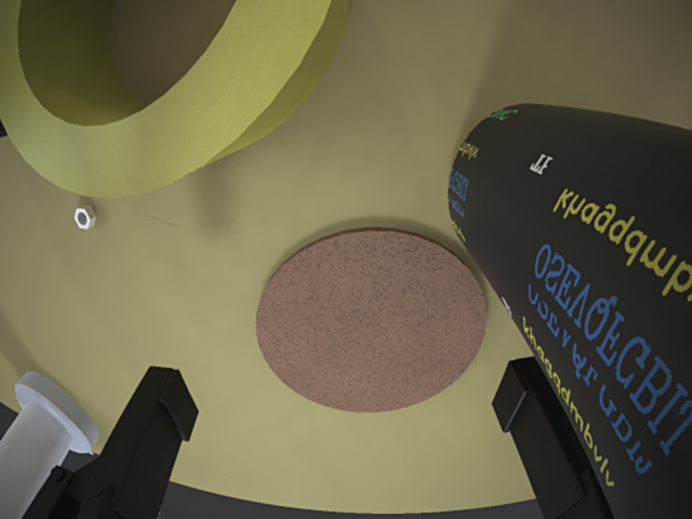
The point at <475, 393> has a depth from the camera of 166 millimetres.
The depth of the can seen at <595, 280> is 38 millimetres.
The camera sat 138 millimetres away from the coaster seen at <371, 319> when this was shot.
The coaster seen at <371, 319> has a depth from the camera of 138 millimetres.
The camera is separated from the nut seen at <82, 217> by 121 millimetres.
